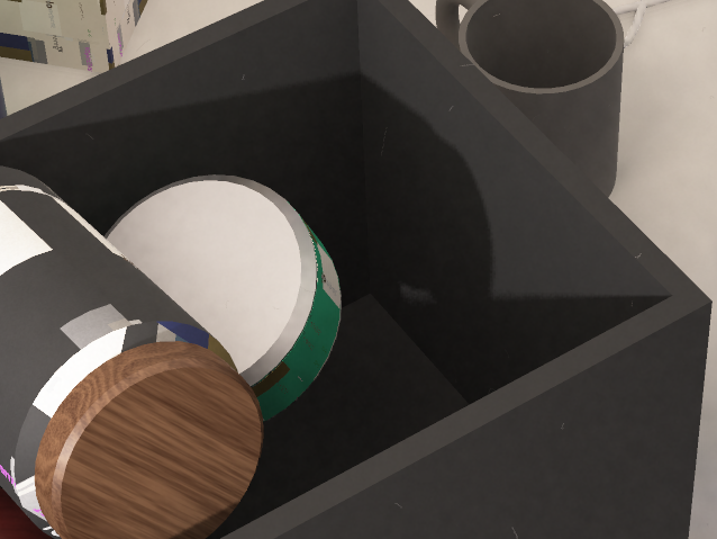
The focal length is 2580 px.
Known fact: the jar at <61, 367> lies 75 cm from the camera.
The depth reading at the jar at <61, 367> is 75 cm.
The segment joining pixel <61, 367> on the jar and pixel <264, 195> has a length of 14 cm.
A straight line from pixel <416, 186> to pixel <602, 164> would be 13 cm long.
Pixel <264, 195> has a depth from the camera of 87 cm.
